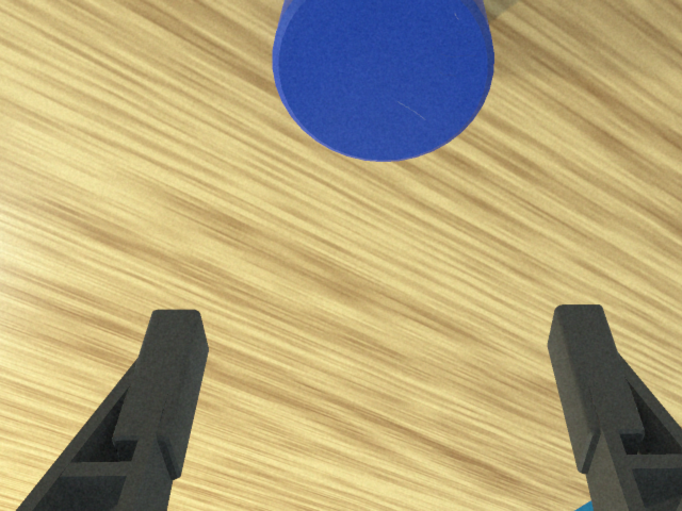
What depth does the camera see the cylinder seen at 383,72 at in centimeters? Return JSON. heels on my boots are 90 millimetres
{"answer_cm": 14.3}
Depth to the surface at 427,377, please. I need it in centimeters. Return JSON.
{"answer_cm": 26.7}
